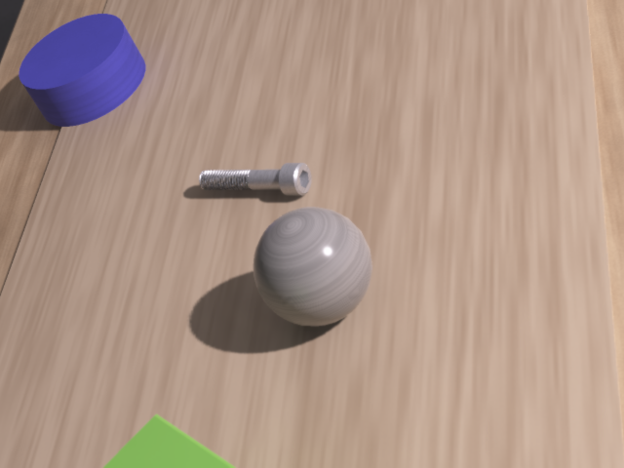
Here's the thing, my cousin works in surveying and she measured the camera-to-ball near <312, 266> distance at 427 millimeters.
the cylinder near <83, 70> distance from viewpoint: 594 millimeters.
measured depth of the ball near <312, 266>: 427 millimeters.
